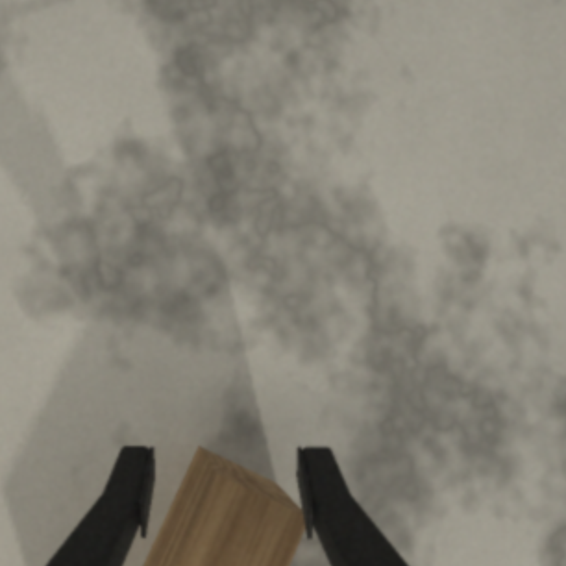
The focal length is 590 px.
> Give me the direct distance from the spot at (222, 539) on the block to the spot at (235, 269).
Approx. 8.7 centimeters
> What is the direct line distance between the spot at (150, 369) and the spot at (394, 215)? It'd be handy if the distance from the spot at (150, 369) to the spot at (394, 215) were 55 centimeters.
Approx. 10.9 centimeters
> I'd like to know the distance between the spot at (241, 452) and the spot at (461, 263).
Approx. 11.1 centimeters
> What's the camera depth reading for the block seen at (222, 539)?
Approx. 17.7 centimeters
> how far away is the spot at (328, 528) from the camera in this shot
Approx. 15.4 centimeters
